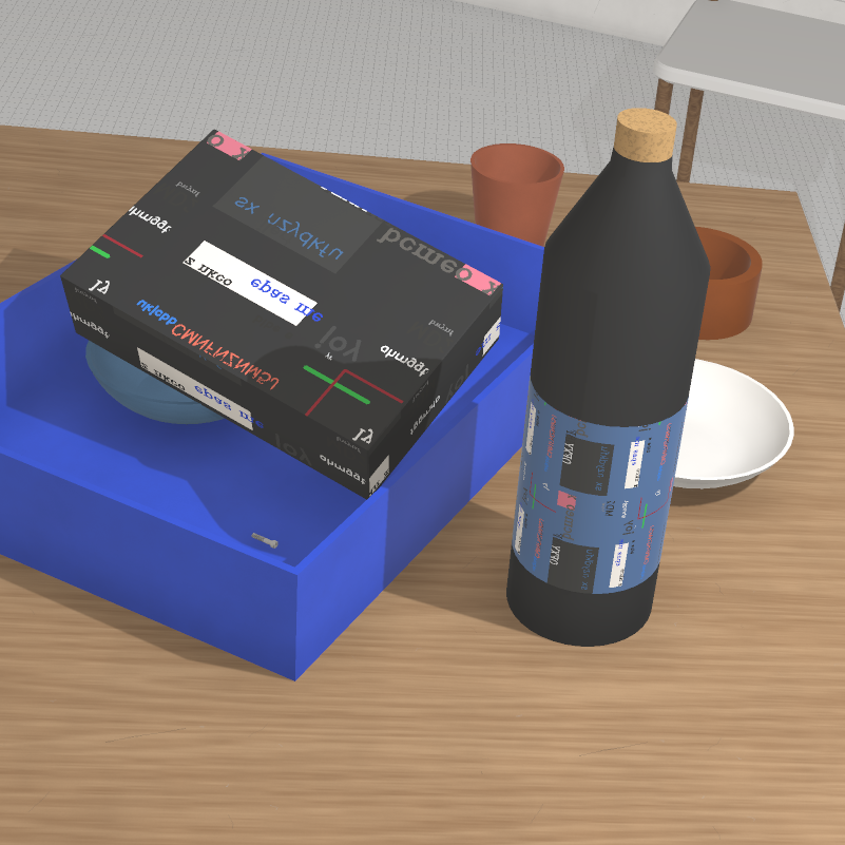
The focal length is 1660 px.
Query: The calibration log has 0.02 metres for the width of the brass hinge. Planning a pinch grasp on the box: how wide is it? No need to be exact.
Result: ~0.16 metres
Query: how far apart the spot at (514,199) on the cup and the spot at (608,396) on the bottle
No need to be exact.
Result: ~0.44 metres
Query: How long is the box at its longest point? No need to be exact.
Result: ~0.23 metres
